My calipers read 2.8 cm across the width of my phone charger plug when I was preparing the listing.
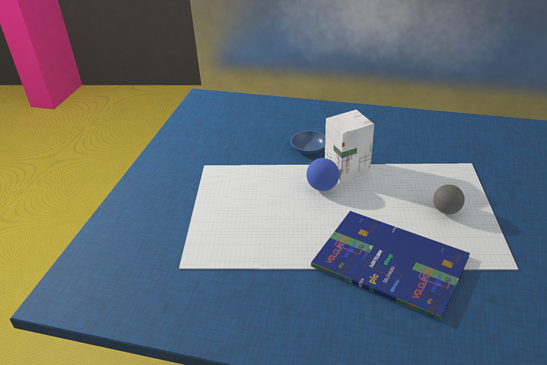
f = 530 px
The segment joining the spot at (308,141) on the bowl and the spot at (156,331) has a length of 58 cm.
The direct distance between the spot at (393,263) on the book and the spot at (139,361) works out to 128 cm.
